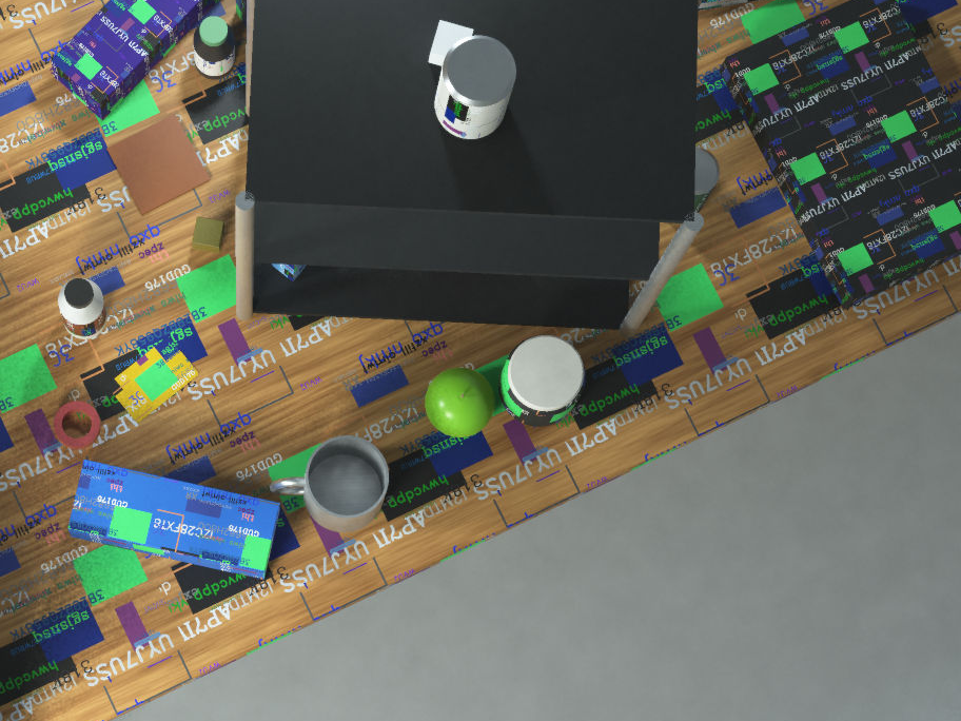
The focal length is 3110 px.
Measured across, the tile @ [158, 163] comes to 0.08 m.
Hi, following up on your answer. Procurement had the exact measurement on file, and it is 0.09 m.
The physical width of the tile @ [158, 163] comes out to 0.09 m.
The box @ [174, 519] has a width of 0.09 m.
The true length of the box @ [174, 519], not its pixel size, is 0.23 m.
